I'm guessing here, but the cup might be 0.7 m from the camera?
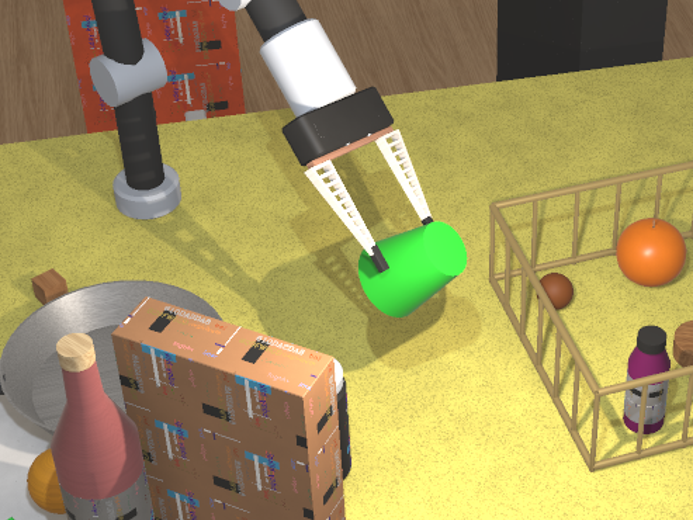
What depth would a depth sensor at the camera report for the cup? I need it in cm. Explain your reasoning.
True size: about 6.7 cm
Endpoints: (390, 237), (434, 292)
Size in the image = sqrt((434 - 390)^2 + (292 - 237)^2) = 70 px
Focal length: about 1600 px
Depth = focal length * true size / size in the image = 1600 * 6.7 / 70 = 153.1 cm
